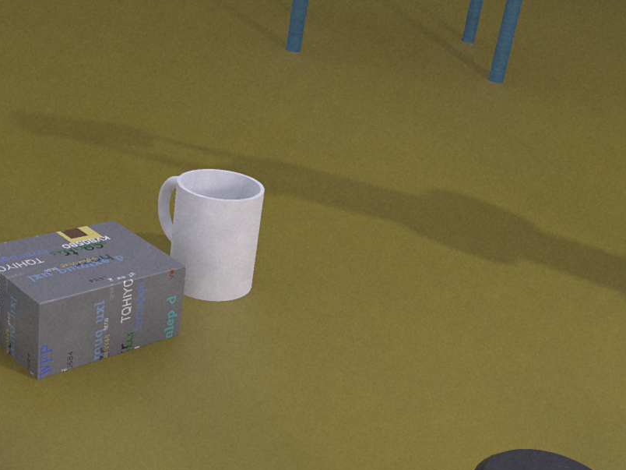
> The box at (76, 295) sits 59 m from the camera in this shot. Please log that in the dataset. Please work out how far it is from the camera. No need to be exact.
I think there's been a mix-up: it looks like 59 centimetres, not 59 m.
